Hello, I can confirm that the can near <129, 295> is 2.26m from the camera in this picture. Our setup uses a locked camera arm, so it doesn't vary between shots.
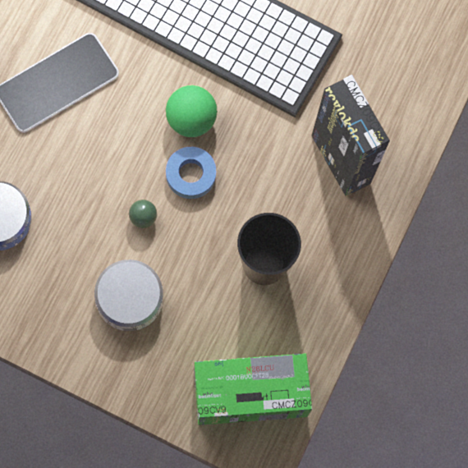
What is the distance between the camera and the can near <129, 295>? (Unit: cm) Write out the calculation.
Distance = 226.0 cm (as stated)
So the depth is 226.0 cm.
